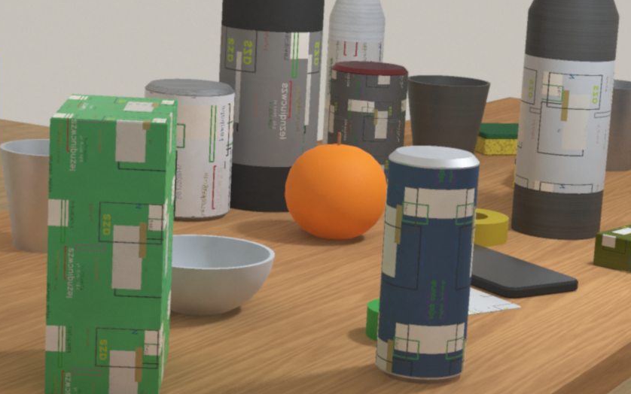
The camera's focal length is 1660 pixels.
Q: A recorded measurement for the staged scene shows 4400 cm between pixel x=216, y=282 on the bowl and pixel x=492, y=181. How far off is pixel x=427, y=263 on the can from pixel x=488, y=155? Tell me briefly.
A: Straight line: 84.1 cm.
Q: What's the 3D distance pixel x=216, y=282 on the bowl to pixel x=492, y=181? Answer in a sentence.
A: It looks closer to 61.9 cm, so I'd double-check that 4400 cm.
